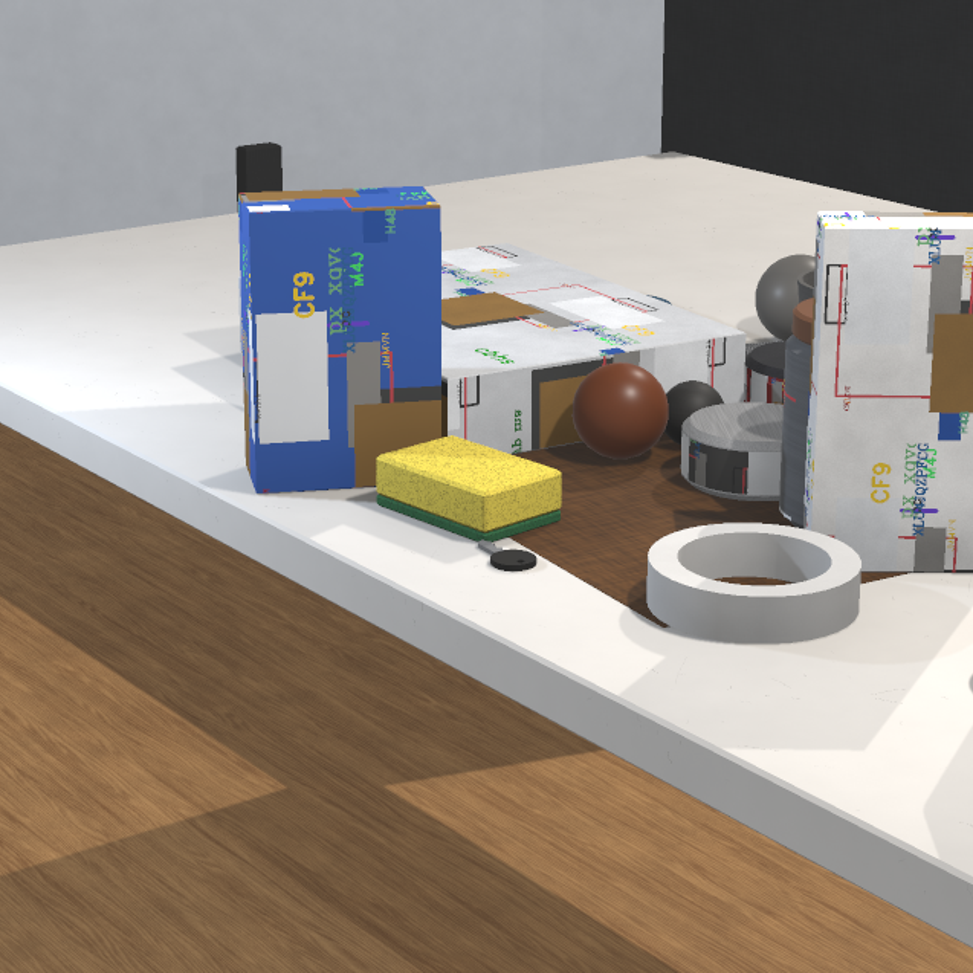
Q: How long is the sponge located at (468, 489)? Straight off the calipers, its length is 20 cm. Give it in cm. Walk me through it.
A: Actual span = 20.0 cm (your figure)
No estimate is needed, so the answer is 20.0 cm.
